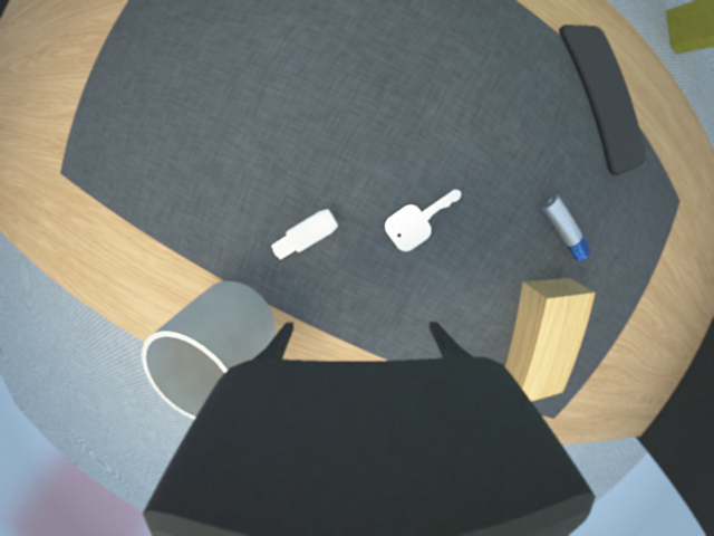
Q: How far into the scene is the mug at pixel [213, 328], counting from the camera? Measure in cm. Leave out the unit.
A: 14.9
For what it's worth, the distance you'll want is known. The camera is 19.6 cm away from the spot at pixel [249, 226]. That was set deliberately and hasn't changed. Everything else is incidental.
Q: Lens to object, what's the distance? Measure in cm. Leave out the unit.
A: 19.6
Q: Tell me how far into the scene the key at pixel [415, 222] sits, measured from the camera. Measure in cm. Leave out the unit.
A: 19.1
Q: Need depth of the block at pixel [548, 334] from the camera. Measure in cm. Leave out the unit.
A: 18.2
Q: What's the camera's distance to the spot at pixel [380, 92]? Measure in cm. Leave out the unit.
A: 16.7
